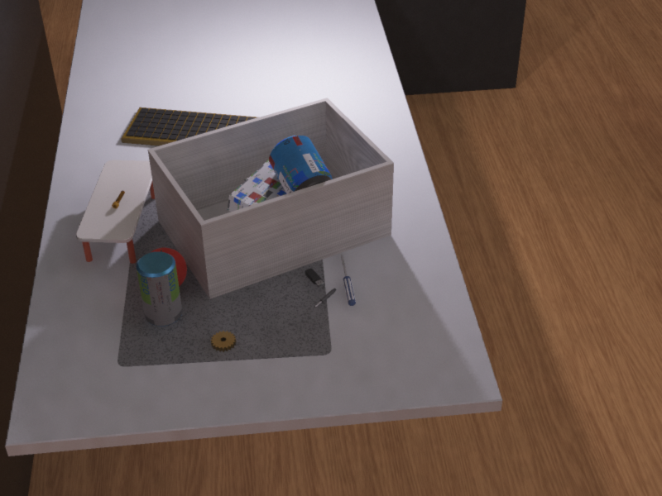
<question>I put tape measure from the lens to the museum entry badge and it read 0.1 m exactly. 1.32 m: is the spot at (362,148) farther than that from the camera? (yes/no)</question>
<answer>yes</answer>
